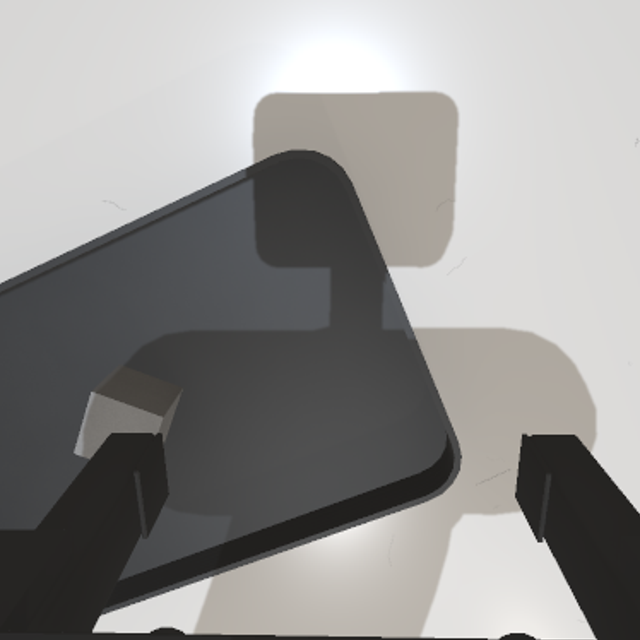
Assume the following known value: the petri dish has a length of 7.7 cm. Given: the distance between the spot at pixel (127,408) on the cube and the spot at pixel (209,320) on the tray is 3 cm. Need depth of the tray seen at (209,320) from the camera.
The depth is 14.9 cm.
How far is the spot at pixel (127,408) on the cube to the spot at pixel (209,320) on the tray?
That's given as 3 cm.
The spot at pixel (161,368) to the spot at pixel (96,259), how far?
Straight line: 3.3 cm.
